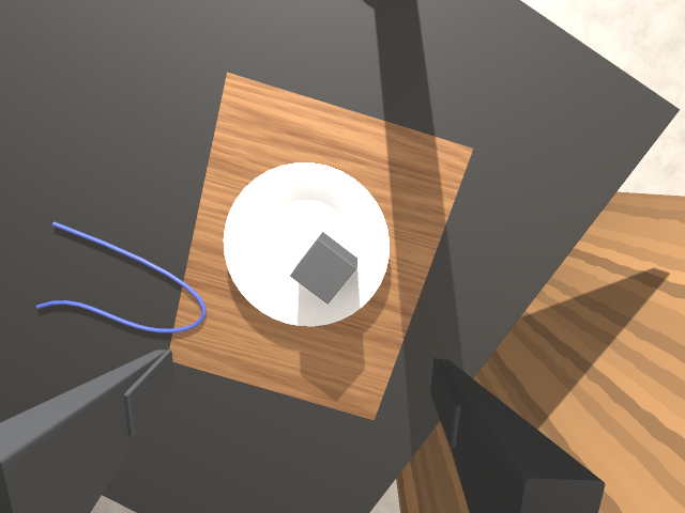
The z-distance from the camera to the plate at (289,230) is 46 cm.
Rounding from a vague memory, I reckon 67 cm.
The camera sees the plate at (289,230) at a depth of 46 cm.
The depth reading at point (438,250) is 46 cm.
